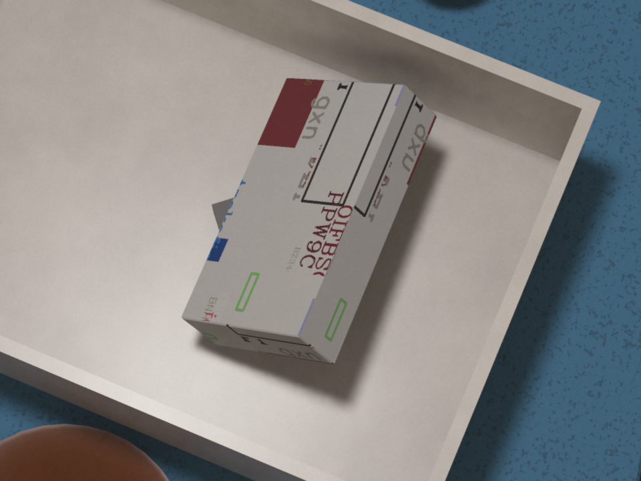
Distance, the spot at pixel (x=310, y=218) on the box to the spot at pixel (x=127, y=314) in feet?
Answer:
Estimated: 0.5ft.
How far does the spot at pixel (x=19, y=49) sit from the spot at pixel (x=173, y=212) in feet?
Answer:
I'd say 0.5ft.
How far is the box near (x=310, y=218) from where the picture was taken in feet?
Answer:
Approximately 4.1ft.
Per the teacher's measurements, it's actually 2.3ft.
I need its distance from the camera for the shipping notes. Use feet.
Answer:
I'll go with the given 2.3ft.
